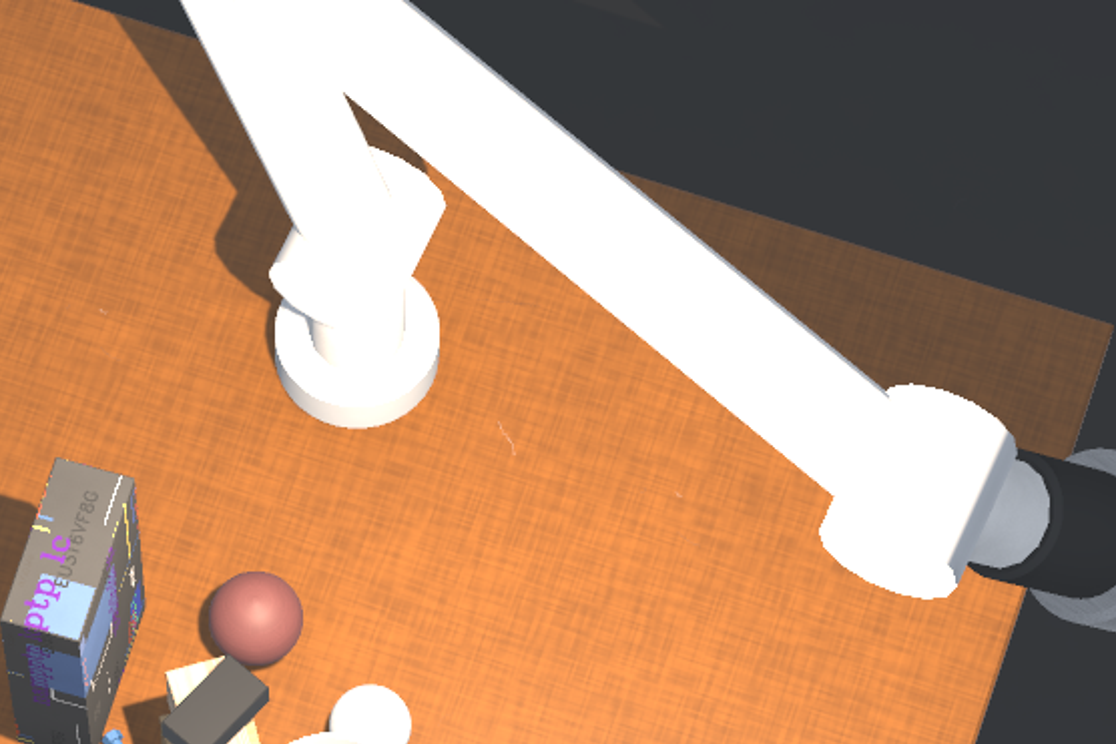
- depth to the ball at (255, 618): 2.94 m.
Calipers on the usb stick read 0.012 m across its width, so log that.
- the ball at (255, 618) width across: 0.05 m.
